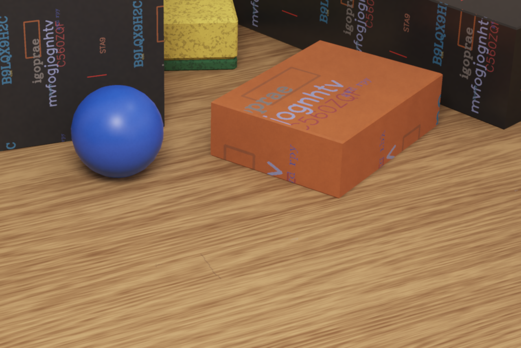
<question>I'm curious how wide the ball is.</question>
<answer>It's about 4 cm across.</answer>
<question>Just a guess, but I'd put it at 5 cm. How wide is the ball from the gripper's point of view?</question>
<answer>It's about 4 cm across.</answer>
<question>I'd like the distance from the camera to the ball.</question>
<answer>It's 61 cm away.</answer>
